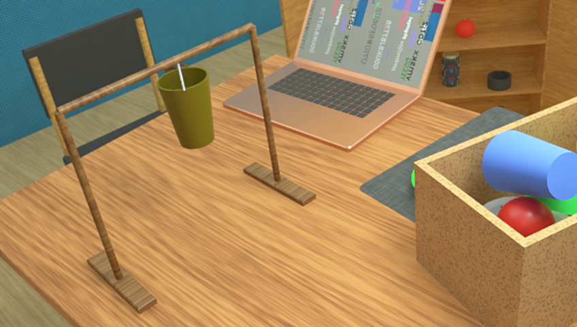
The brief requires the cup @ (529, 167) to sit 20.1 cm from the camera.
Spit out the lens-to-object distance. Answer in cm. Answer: 76.9 cm
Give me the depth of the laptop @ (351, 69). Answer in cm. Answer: 142.6 cm
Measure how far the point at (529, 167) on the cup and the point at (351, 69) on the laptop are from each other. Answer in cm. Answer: 70.5 cm
